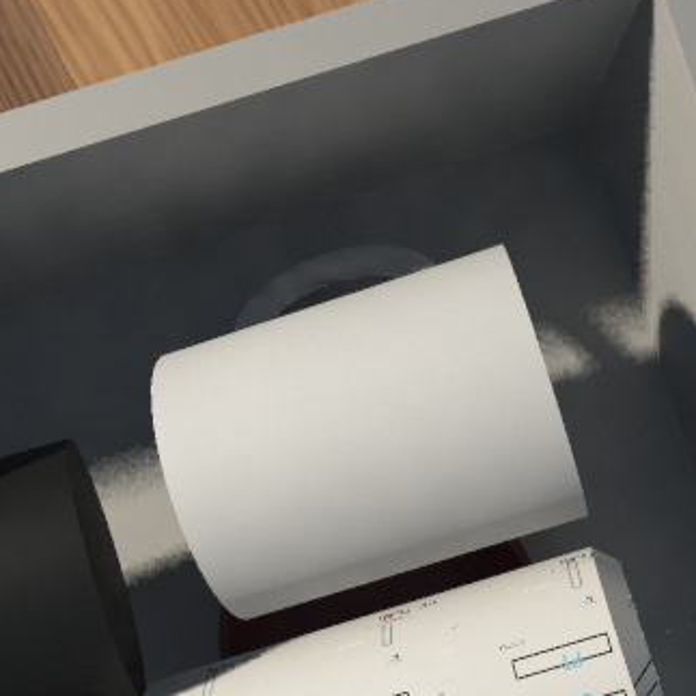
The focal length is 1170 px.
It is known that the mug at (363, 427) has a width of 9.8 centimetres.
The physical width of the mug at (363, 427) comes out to 9.8 centimetres.
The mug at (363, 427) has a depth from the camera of 28.7 centimetres.
